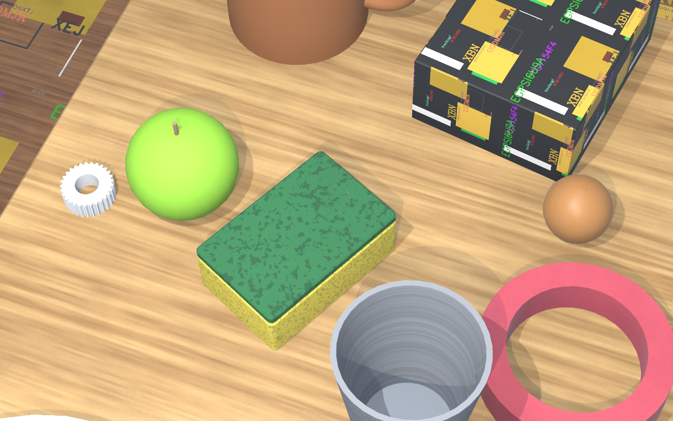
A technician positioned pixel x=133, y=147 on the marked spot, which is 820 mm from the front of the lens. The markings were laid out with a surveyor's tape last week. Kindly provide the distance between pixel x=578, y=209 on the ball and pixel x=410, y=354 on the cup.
roughly 130 mm
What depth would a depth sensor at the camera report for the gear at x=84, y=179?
roughly 861 mm
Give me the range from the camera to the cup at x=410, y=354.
roughly 767 mm
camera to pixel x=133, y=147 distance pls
820 mm
